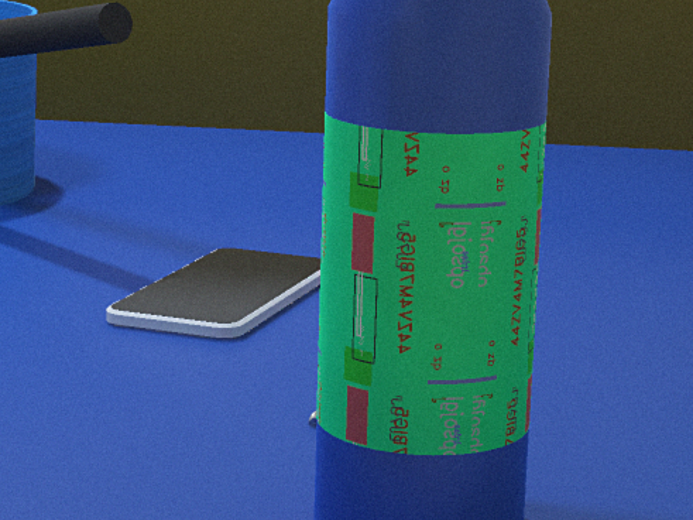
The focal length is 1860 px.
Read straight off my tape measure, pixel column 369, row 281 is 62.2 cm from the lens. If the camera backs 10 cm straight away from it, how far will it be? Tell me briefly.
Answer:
It works out to 72.2 cm.
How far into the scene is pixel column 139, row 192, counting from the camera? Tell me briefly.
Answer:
Pixel column 139, row 192 is at a depth of 122.3 cm.
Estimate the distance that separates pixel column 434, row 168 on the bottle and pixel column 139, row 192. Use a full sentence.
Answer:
A string stretched from pixel column 434, row 168 on the bottle to pixel column 139, row 192 would measure 63.8 cm.
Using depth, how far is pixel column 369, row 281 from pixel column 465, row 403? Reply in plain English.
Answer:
Straight-line distance, pixel column 369, row 281 to pixel column 465, row 403: 5.3 cm.
